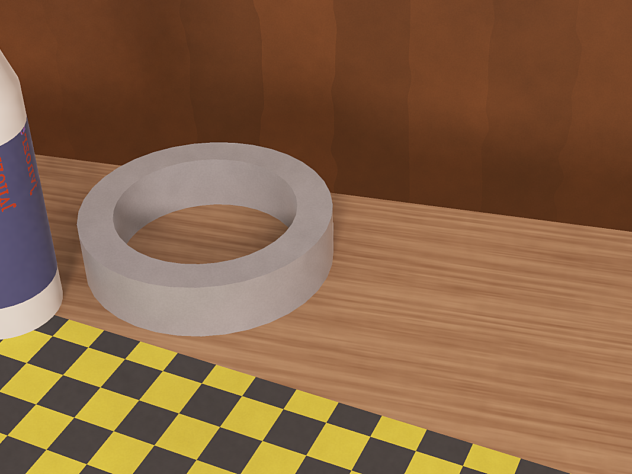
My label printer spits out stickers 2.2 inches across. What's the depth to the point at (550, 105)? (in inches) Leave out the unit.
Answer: 27.6
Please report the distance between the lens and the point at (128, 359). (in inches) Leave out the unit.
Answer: 16
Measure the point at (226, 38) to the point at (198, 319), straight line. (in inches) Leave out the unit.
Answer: 14.4
